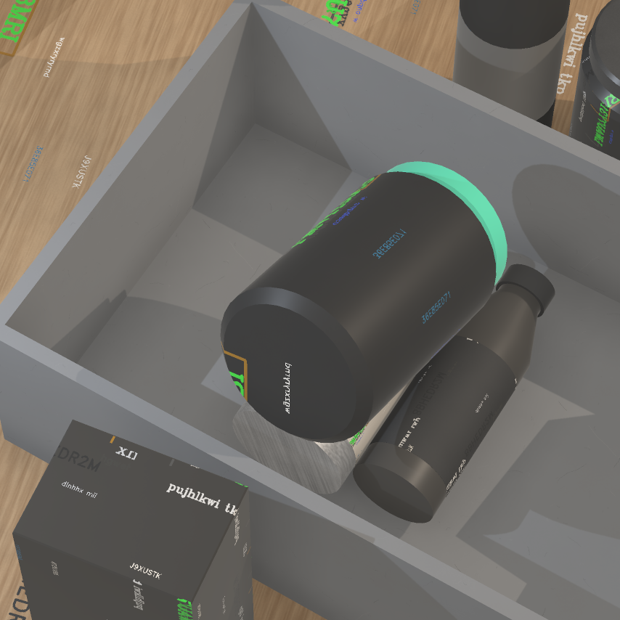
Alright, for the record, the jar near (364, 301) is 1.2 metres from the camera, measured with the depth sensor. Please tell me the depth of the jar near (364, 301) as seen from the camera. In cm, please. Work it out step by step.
Distance from the camera = 120.0 cm (from the question)
Answer: 120.0 cm
